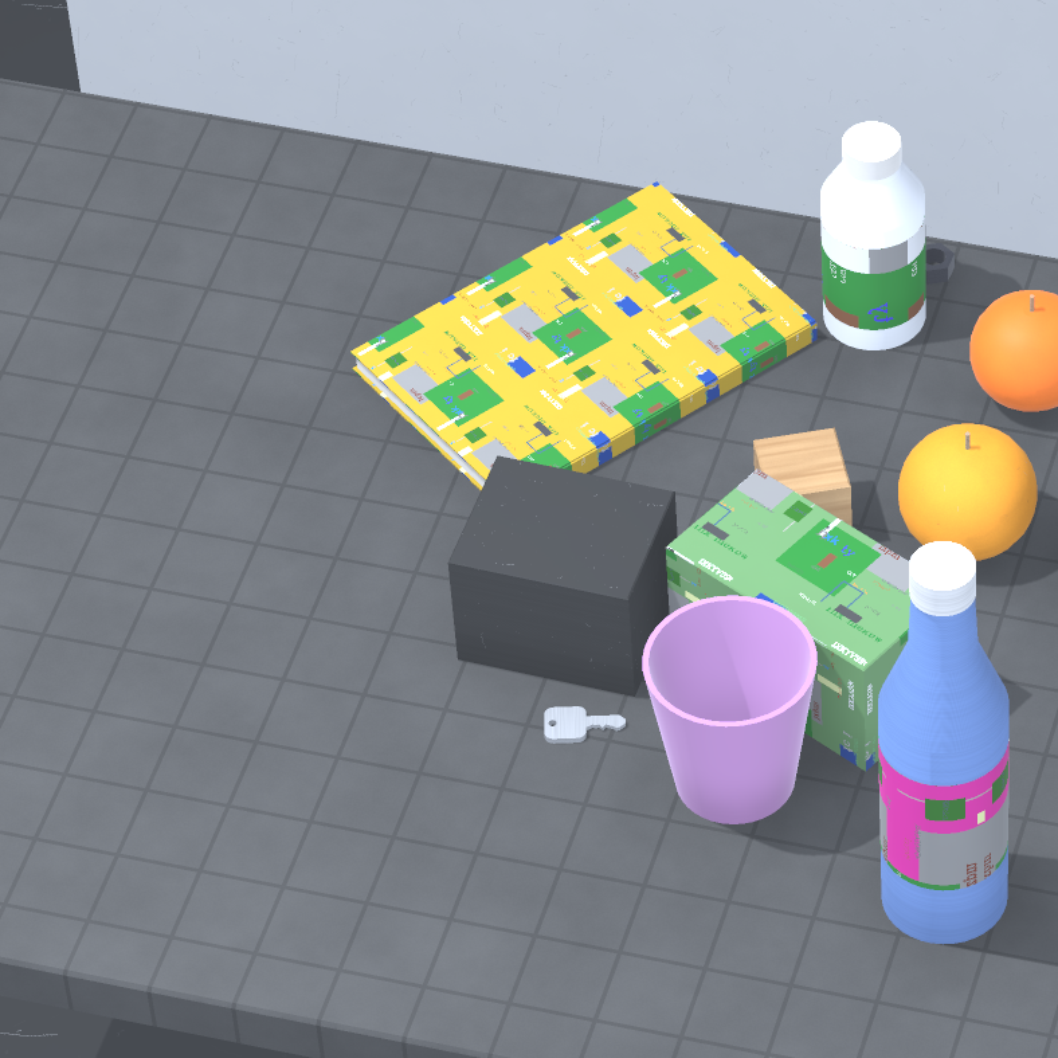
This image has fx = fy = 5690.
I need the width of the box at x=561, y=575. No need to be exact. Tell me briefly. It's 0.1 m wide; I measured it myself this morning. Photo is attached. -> According to the information above, 0.1 m.
